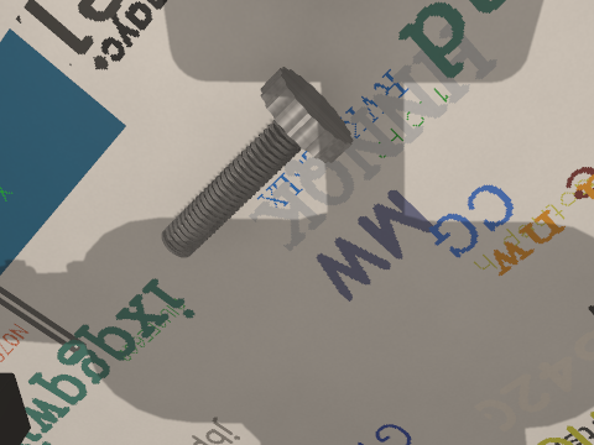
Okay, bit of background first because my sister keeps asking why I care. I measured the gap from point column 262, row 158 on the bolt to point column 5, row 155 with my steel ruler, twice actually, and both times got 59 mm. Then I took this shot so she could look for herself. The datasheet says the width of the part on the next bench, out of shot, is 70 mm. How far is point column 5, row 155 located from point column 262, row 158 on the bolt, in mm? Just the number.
59
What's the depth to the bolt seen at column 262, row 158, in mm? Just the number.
104
